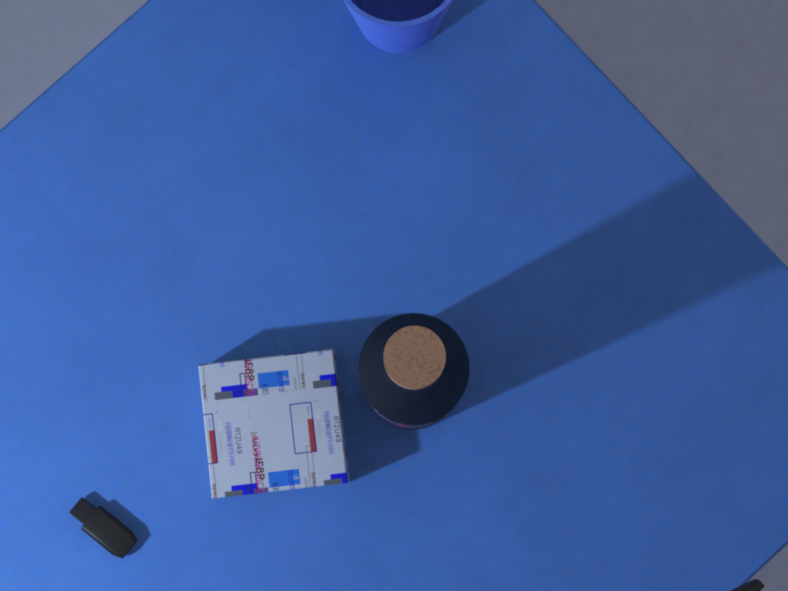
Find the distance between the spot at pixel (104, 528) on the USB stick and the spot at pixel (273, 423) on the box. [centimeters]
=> Approximately 12.4 centimetres.
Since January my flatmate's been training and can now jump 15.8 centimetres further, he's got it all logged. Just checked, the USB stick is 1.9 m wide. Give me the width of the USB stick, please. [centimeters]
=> About 1.9 centimetres, going by the photo. Is 1.9 m a typo?
